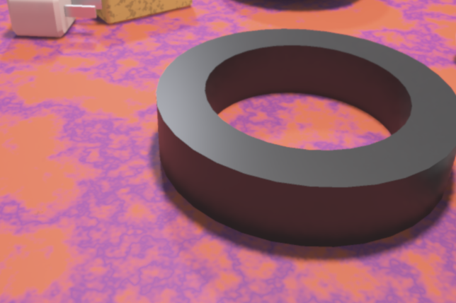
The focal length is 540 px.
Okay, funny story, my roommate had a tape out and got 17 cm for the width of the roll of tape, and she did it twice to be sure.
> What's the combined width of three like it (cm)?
51 cm
